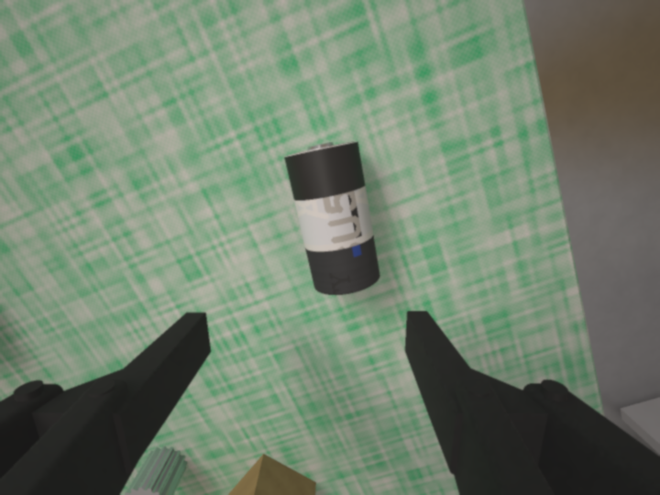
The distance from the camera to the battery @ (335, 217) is 10.4 cm.
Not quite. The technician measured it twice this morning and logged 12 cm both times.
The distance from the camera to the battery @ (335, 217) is 12 cm.
